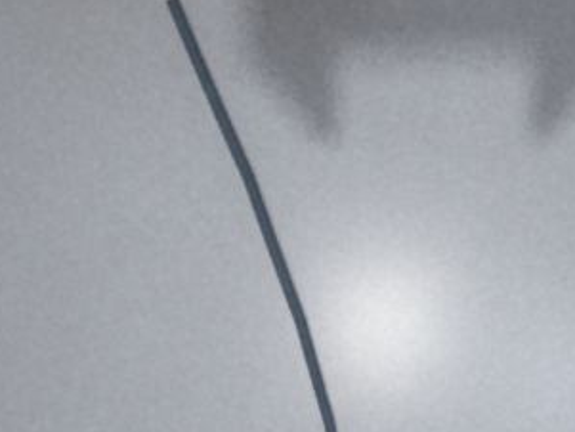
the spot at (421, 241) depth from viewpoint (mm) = 273
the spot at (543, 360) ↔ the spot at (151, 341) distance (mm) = 172
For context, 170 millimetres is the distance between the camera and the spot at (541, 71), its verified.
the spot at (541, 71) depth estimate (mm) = 170
